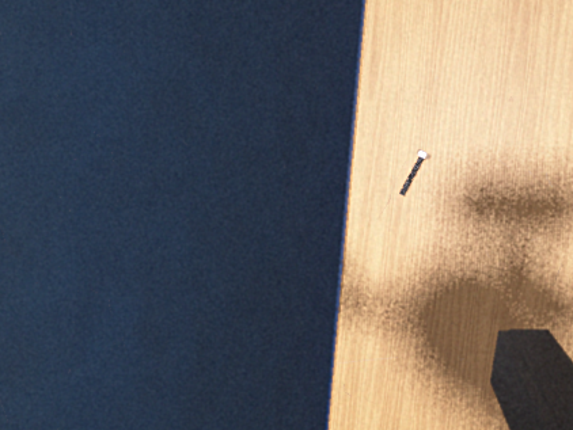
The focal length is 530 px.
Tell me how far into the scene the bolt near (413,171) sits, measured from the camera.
roughly 344 millimeters

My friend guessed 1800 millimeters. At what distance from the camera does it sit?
roughly 344 millimeters

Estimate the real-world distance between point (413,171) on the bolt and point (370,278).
roughly 81 millimeters

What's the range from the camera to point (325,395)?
roughly 1240 millimeters

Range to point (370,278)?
roughly 366 millimeters

